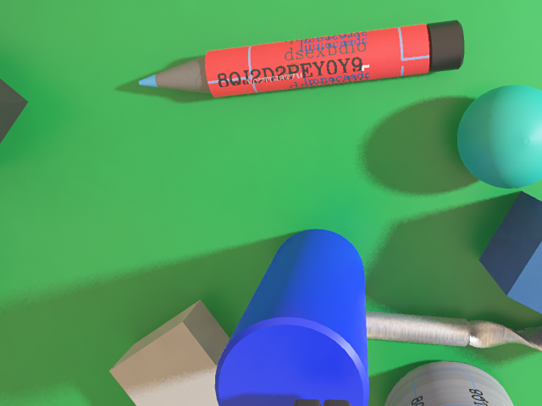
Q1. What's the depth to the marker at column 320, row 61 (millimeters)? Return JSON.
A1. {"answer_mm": 176}

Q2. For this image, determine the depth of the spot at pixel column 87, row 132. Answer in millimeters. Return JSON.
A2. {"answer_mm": 213}

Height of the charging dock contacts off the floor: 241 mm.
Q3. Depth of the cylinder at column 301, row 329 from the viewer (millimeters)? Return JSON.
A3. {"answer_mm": 119}

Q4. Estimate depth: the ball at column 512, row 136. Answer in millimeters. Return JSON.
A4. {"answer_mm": 154}

